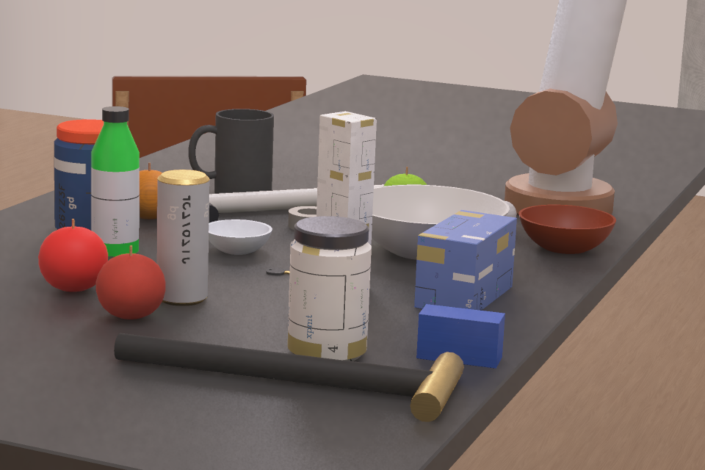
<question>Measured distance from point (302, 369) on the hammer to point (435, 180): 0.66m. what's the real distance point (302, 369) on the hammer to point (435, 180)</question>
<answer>It comes to 0.66m.</answer>
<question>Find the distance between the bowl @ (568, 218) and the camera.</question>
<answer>The camera is 1.53m from the bowl @ (568, 218).</answer>
